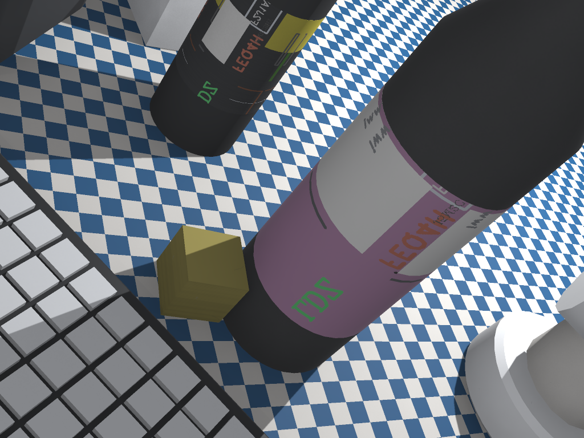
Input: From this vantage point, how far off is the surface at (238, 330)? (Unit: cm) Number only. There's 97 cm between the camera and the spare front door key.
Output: 37.1
